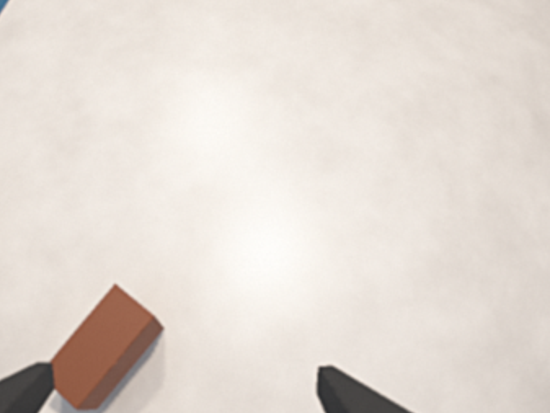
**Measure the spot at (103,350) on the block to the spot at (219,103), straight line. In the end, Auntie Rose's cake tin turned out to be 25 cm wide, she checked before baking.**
22 cm

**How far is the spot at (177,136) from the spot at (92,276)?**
12.9 cm

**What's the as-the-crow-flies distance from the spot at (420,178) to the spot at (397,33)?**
16 cm

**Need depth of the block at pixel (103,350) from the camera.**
25.5 cm

